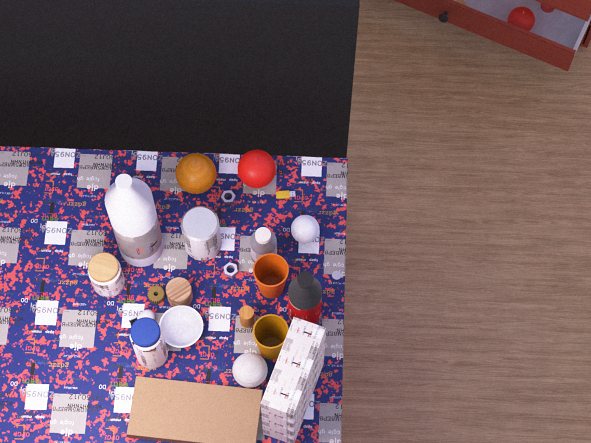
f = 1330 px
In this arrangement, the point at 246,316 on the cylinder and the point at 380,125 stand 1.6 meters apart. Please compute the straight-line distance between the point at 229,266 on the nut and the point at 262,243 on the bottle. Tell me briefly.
Straight line: 0.15 meters.

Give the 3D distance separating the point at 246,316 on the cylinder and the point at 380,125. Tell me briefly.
1.6 meters

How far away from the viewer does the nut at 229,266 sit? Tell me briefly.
3.38 meters.

